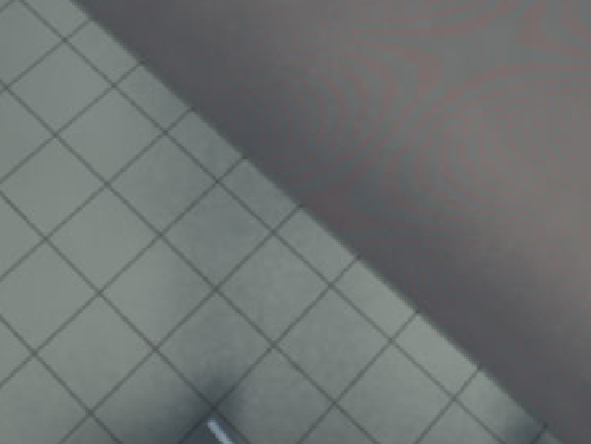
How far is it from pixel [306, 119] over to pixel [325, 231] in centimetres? 75 cm
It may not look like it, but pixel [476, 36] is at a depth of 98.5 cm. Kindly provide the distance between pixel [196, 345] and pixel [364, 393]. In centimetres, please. 4.9 cm
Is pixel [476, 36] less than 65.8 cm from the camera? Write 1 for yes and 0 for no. 0
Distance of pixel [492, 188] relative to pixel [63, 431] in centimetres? 78.4 cm
